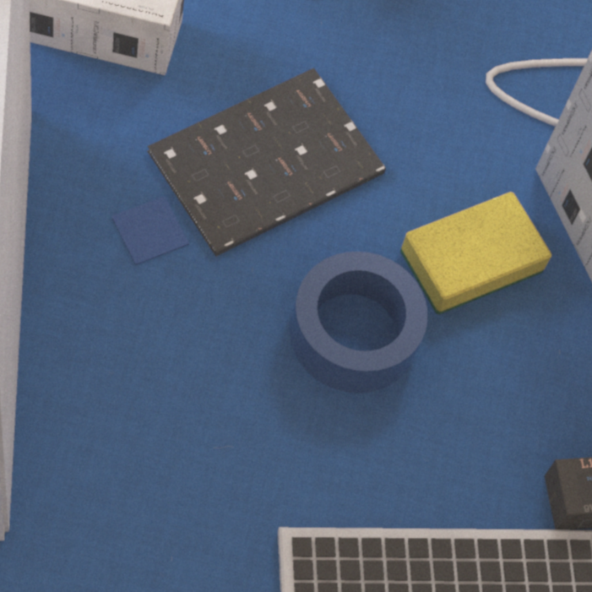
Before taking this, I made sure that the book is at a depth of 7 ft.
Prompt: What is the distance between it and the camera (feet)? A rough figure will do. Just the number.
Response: 7

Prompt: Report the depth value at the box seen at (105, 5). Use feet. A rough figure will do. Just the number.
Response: 7

